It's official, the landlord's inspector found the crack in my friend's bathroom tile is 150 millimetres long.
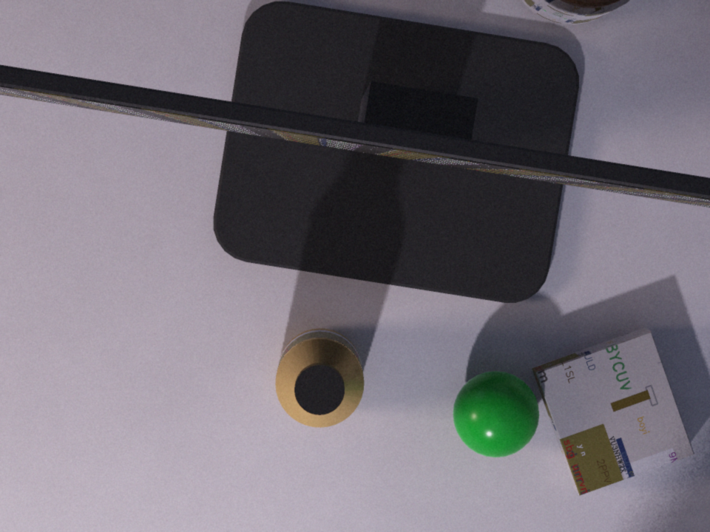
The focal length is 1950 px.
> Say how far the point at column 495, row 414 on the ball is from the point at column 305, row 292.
150 millimetres.
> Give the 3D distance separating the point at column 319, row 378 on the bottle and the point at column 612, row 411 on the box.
208 millimetres.
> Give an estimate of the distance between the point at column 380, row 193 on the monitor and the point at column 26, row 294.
239 millimetres.
